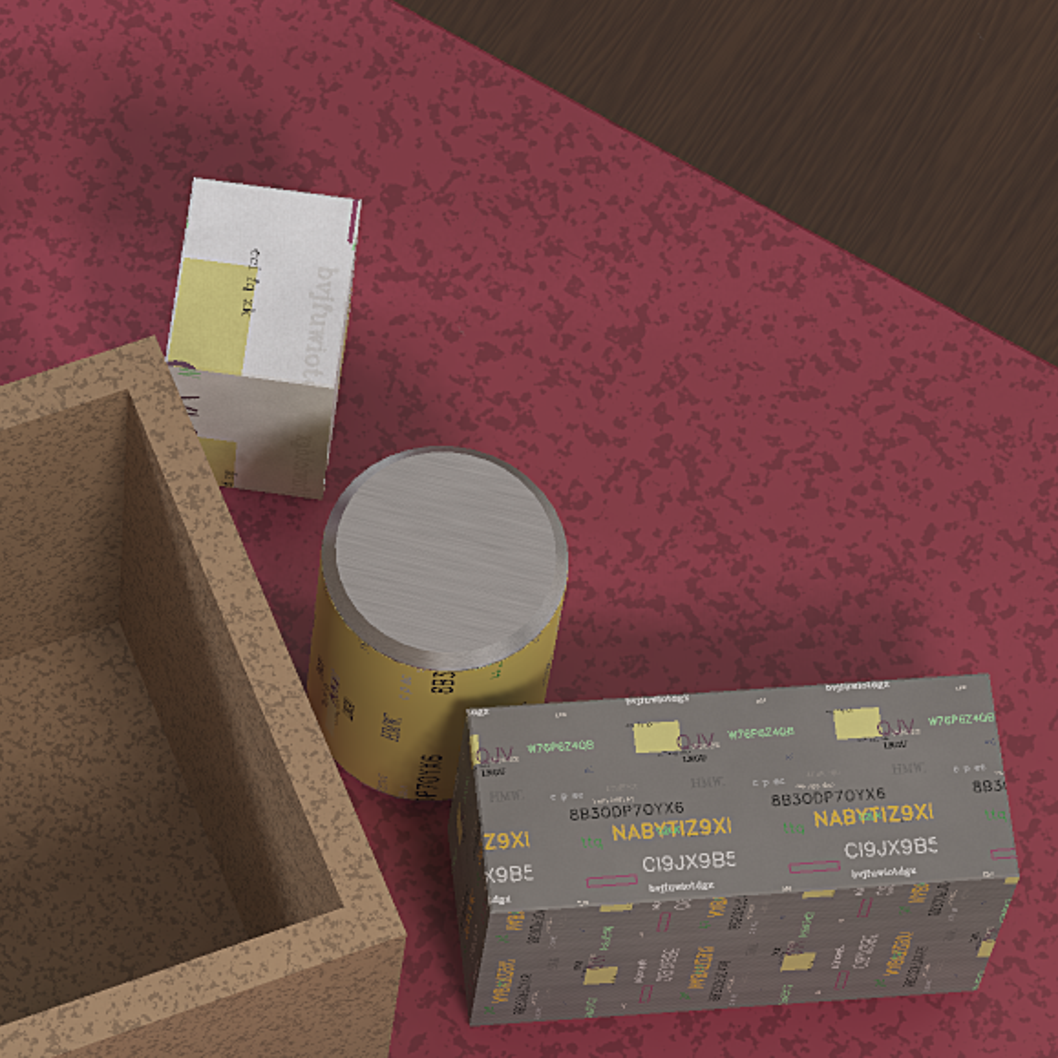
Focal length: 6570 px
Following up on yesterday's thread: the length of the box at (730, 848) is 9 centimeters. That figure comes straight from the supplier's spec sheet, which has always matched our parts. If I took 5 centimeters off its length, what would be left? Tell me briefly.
That would be 4 centimeters.
